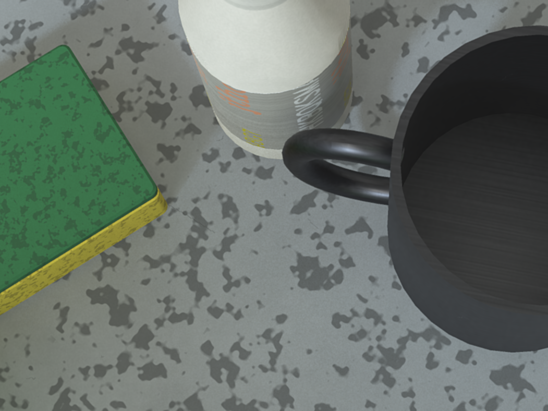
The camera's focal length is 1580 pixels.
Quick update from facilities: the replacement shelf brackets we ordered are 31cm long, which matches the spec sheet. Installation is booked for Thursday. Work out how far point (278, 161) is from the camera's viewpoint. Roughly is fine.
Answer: That's 58cm.
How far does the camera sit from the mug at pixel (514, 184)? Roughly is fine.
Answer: 57cm.
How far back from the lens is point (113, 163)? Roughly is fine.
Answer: 55cm from the camera.
